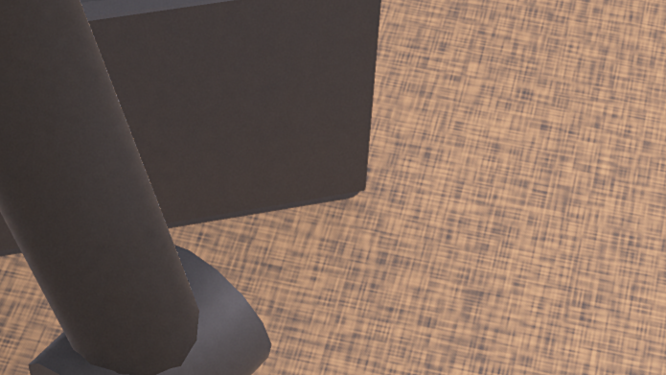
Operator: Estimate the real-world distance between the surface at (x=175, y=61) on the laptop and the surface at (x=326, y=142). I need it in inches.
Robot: About 4.6 inches.
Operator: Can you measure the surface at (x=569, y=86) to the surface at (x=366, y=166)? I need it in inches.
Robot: About 5.7 inches.
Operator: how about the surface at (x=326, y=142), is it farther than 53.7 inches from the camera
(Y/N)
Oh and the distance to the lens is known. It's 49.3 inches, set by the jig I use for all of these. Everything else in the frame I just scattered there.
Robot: N.
